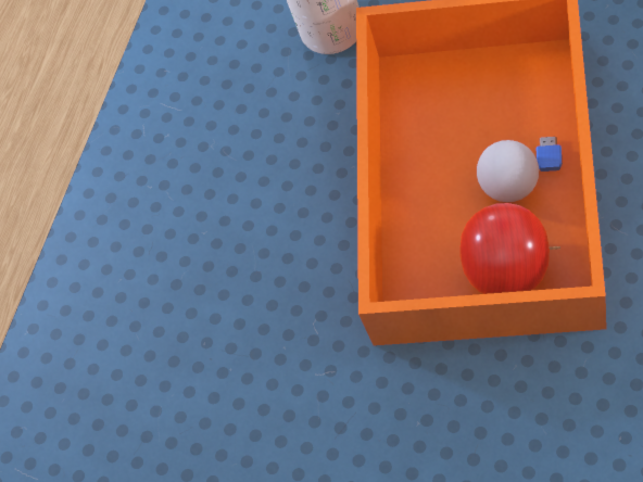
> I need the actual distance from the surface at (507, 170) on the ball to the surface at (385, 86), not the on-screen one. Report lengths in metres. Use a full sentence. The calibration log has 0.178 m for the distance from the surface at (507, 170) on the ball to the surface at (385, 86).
Taking depth into account, the surface at (507, 170) on the ball and the surface at (385, 86) are 0.178 m apart.
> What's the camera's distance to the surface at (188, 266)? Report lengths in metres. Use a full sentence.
The distance from the camera to the surface at (188, 266) is 1.254 m.
